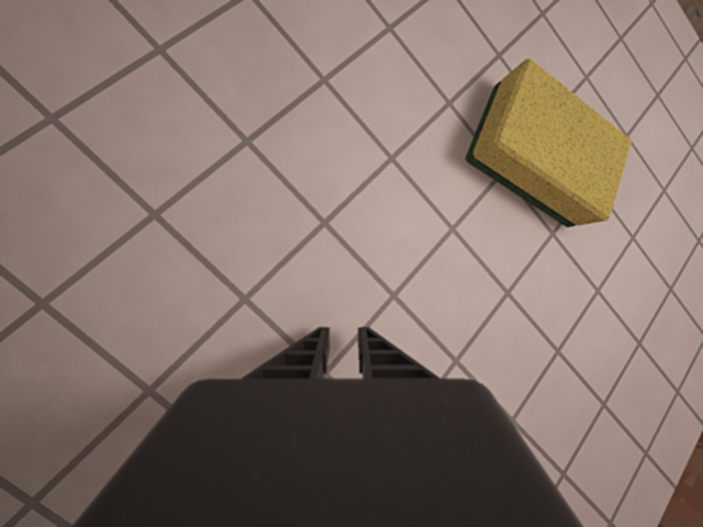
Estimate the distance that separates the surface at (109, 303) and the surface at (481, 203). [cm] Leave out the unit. 19.8
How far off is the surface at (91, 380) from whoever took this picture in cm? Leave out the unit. 12.2
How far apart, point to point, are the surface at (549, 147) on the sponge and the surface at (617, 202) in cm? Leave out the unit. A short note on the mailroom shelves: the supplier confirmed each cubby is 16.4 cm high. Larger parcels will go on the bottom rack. 10
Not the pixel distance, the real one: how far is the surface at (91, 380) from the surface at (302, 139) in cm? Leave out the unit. 14.2
